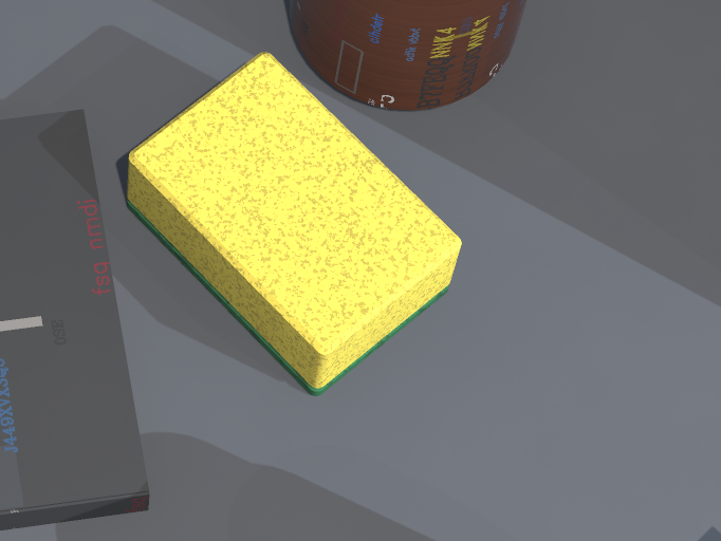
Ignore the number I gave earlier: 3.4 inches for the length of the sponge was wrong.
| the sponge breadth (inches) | 2.9 |
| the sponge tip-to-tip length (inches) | 4.3 |
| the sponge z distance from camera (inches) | 38.2 |
